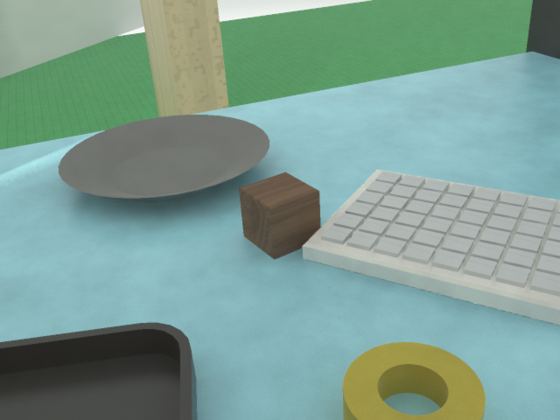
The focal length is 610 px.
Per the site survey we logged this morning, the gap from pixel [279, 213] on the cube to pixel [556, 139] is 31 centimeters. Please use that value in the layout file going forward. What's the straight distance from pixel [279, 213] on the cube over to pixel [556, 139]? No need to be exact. 31 centimeters
